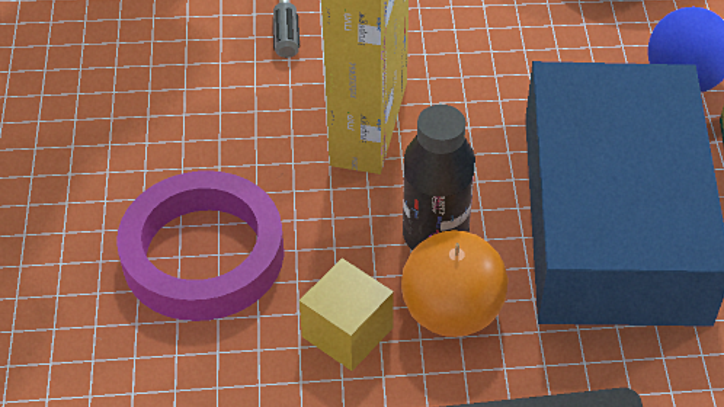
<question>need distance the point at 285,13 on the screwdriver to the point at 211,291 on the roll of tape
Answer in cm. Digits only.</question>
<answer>26.4</answer>
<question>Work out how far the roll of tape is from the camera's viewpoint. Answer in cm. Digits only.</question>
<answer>83.2</answer>
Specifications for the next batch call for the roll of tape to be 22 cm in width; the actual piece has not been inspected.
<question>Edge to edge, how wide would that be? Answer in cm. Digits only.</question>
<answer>10.4</answer>
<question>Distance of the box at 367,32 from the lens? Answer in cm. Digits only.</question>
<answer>82.3</answer>
